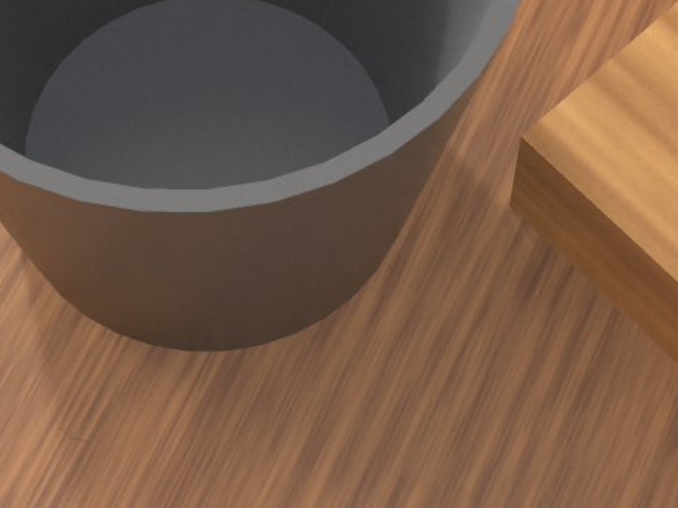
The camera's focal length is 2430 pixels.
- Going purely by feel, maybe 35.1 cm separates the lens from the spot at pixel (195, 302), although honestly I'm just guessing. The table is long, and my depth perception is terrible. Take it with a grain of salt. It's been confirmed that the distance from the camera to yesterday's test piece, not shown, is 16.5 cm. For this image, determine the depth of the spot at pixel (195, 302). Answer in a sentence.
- The distance between the lens and the spot at pixel (195, 302) is 33.7 cm.
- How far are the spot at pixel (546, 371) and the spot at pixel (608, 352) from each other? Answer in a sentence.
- The direct distance between the spot at pixel (546, 371) and the spot at pixel (608, 352) works out to 1 cm.
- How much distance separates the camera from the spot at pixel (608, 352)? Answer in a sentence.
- The camera is separated from the spot at pixel (608, 352) by 36.8 cm.
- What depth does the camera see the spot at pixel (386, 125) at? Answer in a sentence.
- The spot at pixel (386, 125) sits 38 cm from the camera.
